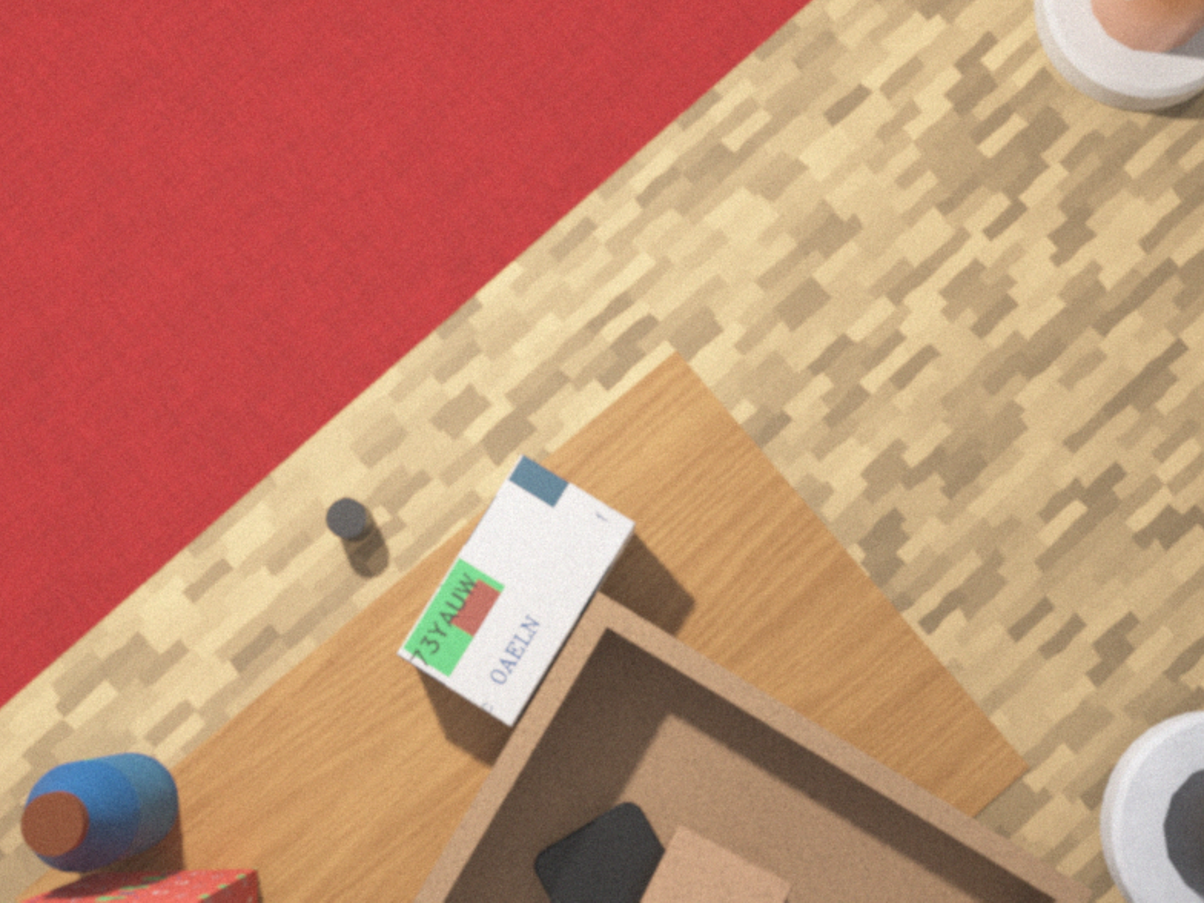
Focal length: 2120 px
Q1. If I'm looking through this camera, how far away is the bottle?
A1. 104.5 cm

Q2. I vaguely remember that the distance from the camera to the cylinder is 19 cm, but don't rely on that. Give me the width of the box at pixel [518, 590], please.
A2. 7.3 cm

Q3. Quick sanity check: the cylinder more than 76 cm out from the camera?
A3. Yes

